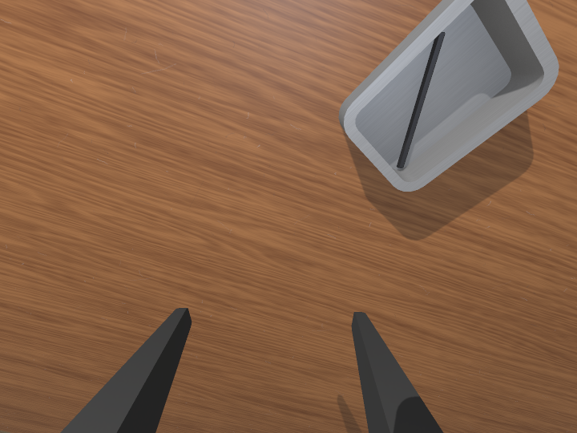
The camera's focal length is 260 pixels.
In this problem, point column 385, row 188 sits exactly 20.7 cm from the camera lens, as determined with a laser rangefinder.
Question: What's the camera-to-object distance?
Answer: It's 20.7 cm away.

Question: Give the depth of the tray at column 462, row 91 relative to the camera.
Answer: Depth: 16.9 cm.

